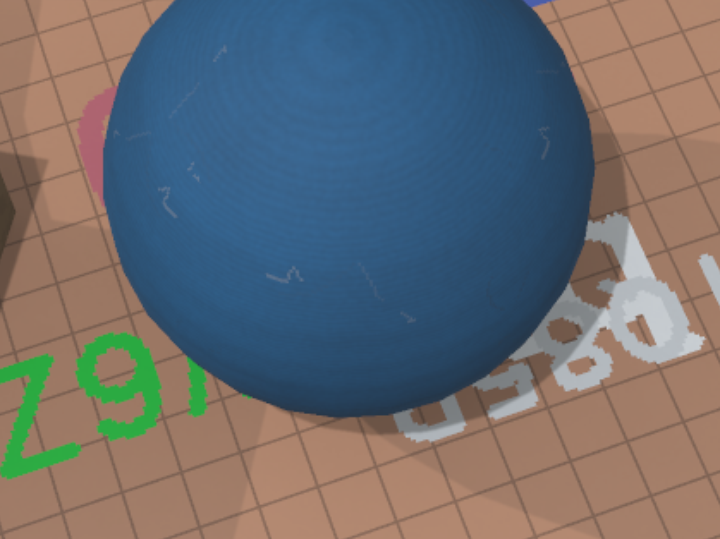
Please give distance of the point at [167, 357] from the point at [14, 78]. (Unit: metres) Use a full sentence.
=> The Euclidean distance from the point at [167, 357] to the point at [14, 78] measures 0.051 m.
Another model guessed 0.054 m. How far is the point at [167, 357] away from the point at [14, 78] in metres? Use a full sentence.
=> The point at [167, 357] and the point at [14, 78] are 0.051 m apart.
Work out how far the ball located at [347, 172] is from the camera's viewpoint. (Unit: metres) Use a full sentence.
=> Along the camera's viewing axis, the ball located at [347, 172] is 0.223 m out.
